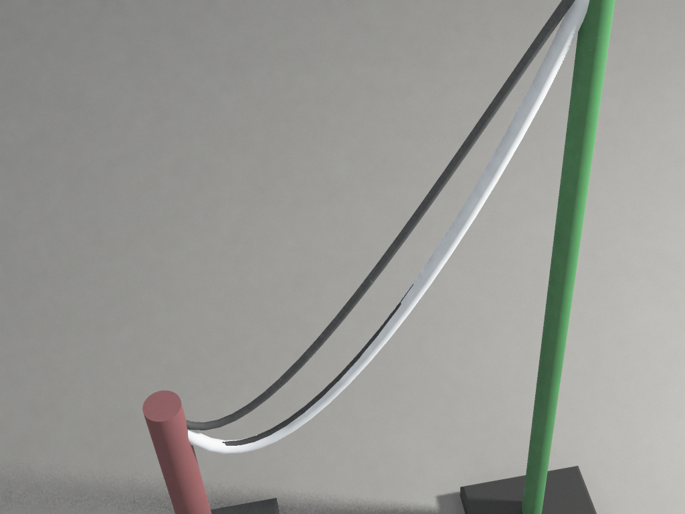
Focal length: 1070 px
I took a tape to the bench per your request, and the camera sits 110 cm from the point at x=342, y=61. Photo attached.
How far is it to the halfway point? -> 55 cm
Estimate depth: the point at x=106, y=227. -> 94.2 cm
